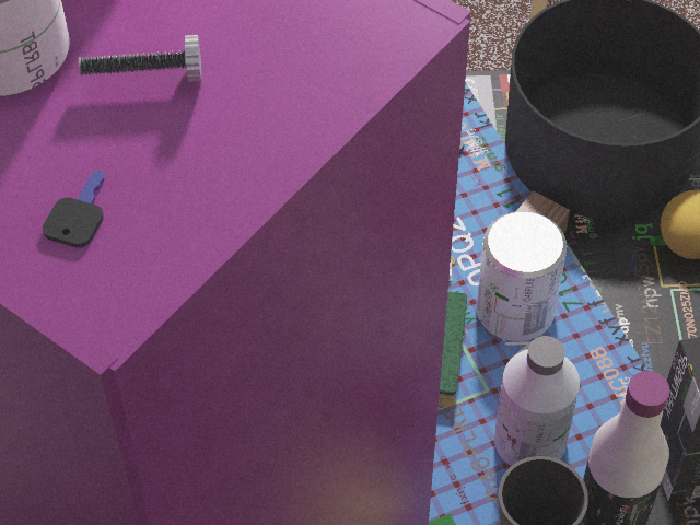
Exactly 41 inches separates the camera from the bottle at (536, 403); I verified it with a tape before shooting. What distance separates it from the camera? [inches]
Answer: 41 inches
